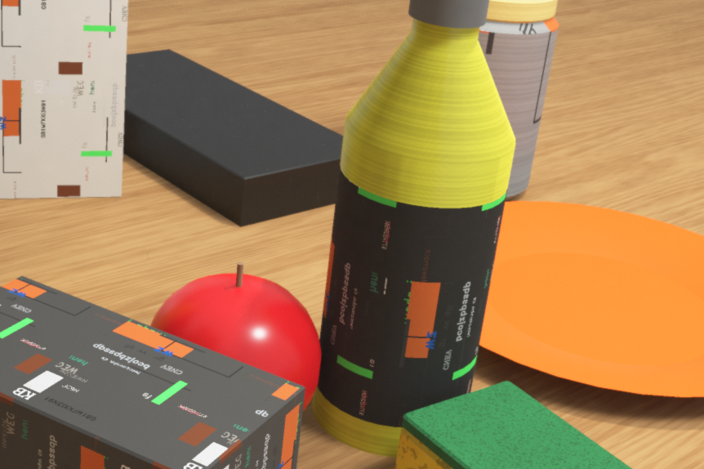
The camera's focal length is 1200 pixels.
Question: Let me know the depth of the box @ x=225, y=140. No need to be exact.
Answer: about 29 in

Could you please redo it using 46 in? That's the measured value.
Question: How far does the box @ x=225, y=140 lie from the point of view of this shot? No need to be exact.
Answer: 46 in

